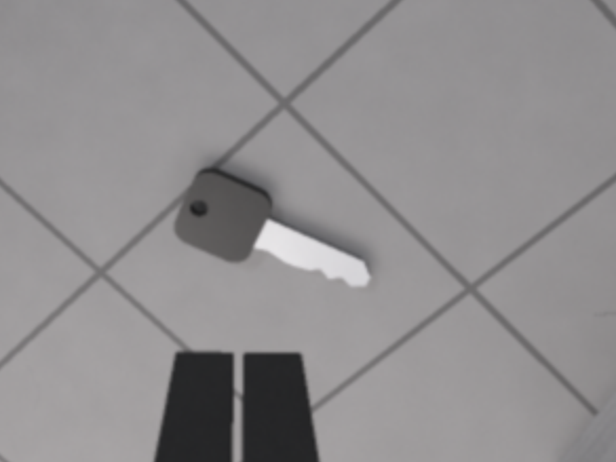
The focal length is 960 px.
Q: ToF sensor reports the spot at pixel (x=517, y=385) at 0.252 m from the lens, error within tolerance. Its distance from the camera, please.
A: 0.252 m.
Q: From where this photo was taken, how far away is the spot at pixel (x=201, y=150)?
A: 0.228 m.
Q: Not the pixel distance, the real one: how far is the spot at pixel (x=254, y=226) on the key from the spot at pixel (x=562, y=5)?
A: 0.087 m.
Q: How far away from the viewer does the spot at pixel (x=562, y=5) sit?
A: 0.21 m.
